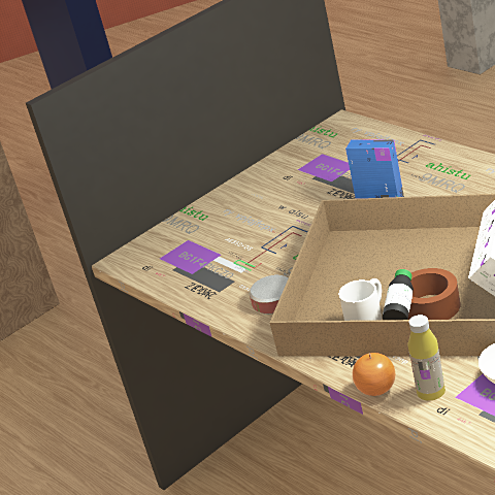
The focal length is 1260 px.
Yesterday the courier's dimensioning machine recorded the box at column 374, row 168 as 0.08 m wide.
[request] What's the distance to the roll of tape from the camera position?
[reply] About 1.89 m
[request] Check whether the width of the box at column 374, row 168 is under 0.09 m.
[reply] Yes
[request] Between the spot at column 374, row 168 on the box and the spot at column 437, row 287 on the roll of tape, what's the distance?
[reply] About 0.26 m
